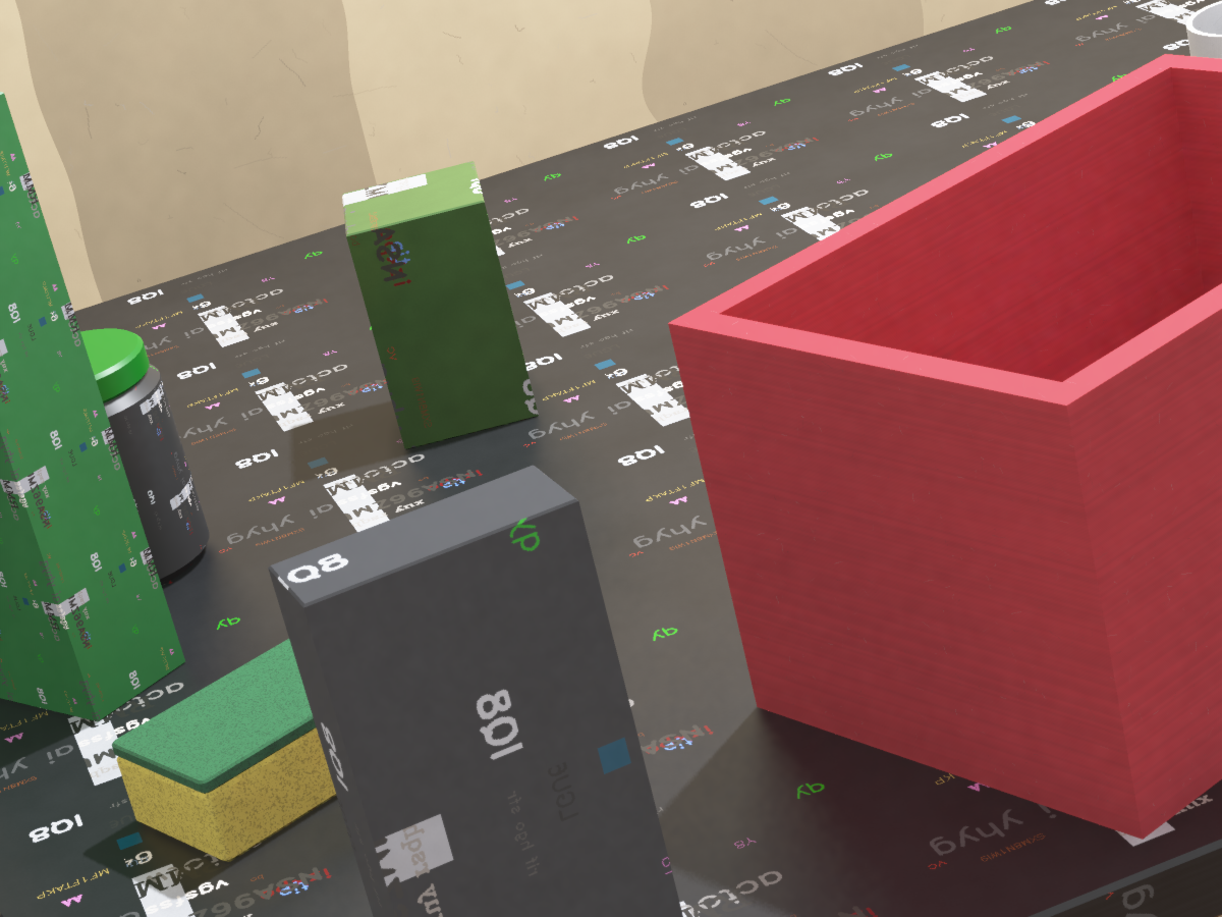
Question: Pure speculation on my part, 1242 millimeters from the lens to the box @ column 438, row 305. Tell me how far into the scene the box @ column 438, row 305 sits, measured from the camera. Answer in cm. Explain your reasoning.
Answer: Actual size ≈ 7.1 cm
Edges: (370, 322), (505, 288)
Size in the image = sqrt((505 - 370)^2 + (322 - 288)^2) = 139 px
Focal length ≈ 2920 px
Depth = focal length * actual size / size in the image = 2920 * 7.1 / 139 = 149.2 cm
